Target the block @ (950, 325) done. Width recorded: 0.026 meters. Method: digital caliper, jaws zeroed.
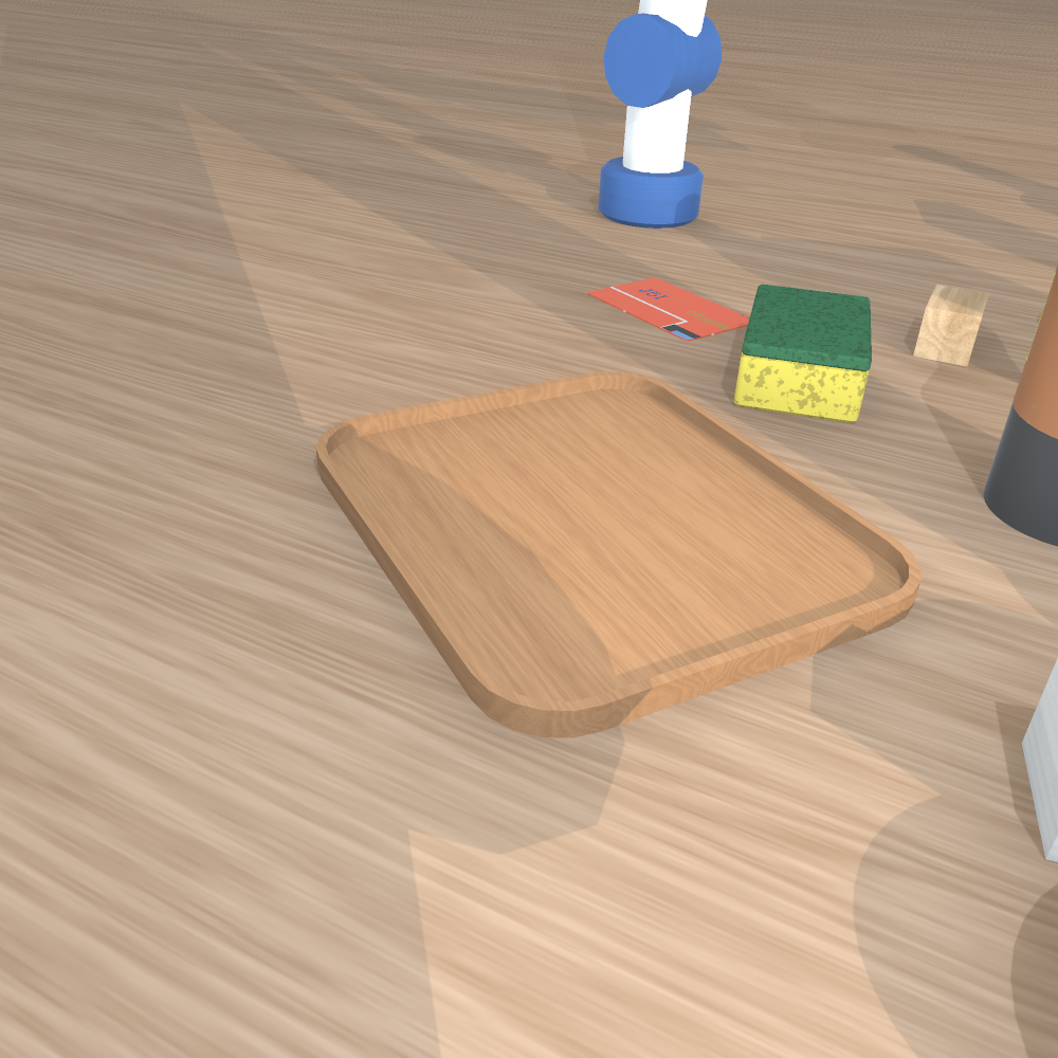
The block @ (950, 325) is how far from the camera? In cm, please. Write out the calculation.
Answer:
Actual size ≈ 2.6 cm (given)
Endpoints: (924, 317), (977, 331)
Size in pixels = sqrt((977 - 924)^2 + (331 - 317)^2) = 55 px
Focal length ≈ 990 px
Depth = focal length * actual size / size in pixels = 990 * 2.6 / 55 = 46.8 cm
